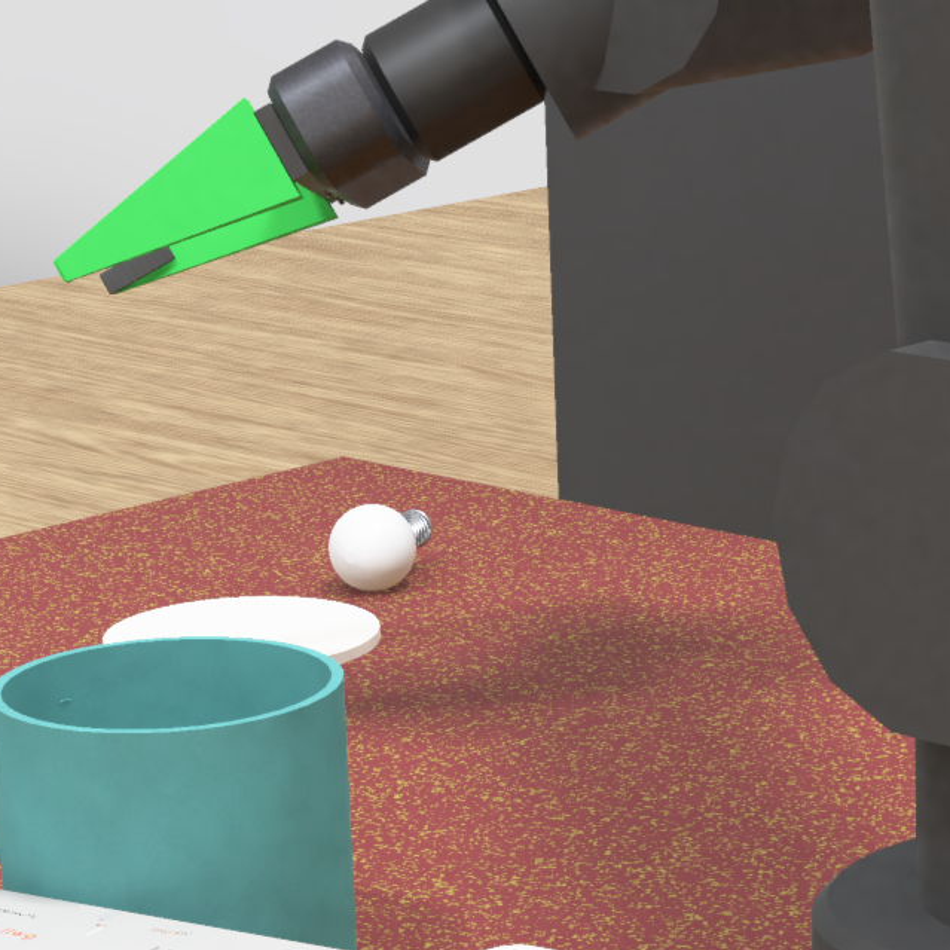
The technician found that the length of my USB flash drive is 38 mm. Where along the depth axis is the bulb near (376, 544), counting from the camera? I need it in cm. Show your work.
Physical size: about 2.9 cm
Edge pixels: (341, 519), (410, 564)
Size in pixels = sqrt((410 - 341)^2 + (564 - 519)^2) = 82 px
Focal length: about 4100 px
Distance = focal length * physical size / size in pixels = 4100 * 2.9 / 82 = 145.0 cm
